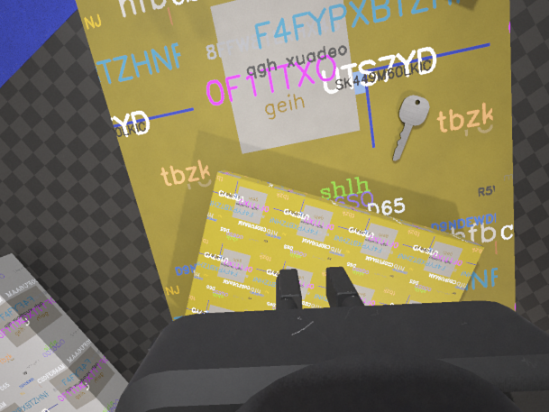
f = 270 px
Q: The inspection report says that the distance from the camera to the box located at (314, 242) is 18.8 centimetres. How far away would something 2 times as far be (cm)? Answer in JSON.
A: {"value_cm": 37.6}
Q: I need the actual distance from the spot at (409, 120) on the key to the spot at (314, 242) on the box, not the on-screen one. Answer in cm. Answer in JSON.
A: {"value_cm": 10.7}
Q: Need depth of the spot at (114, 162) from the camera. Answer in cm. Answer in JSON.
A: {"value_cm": 20.5}
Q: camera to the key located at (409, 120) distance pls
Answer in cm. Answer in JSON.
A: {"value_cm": 18.6}
